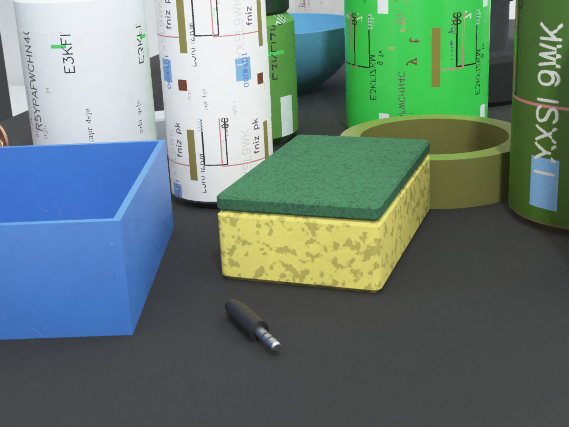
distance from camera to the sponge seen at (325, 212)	13 inches
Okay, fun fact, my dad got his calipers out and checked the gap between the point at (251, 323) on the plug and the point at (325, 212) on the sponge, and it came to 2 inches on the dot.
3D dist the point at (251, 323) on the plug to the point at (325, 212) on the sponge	2 inches
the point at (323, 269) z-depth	12 inches
